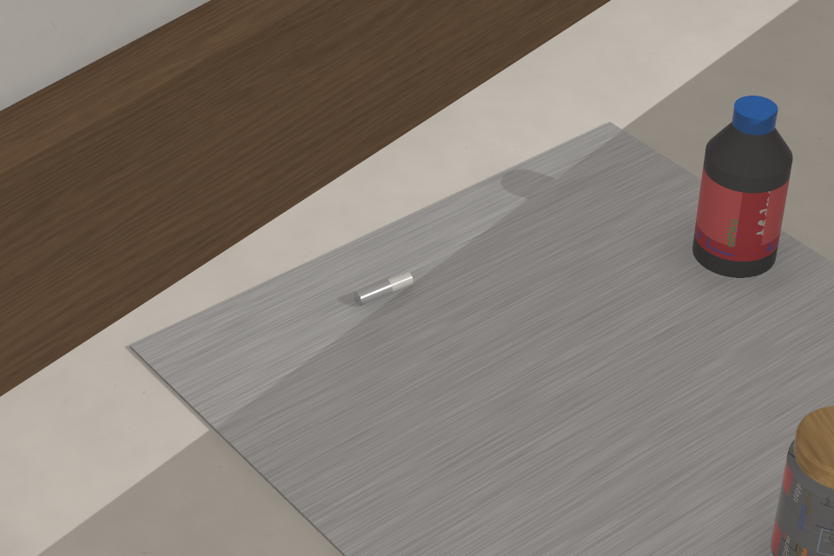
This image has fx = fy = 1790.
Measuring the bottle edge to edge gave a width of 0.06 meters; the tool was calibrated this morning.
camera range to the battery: 1.27 meters
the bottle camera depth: 1.25 meters
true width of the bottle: 0.06 meters
